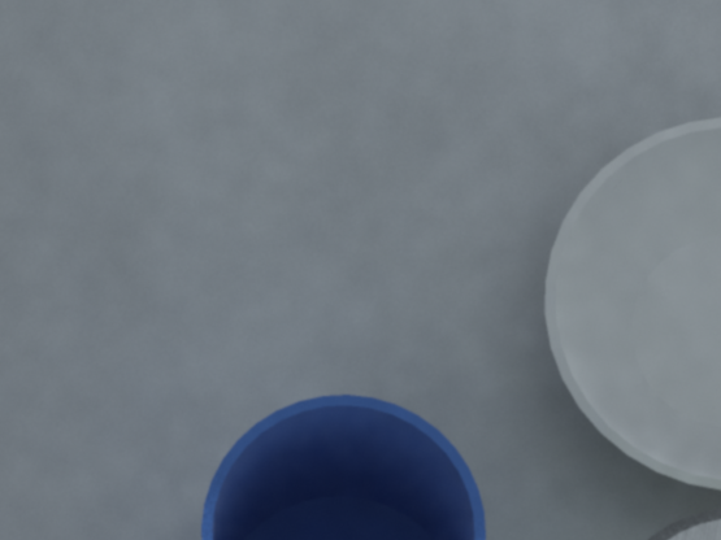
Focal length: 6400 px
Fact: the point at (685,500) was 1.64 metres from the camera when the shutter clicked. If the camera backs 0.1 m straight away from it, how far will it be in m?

1.74 m.

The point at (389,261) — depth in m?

1.66 m.

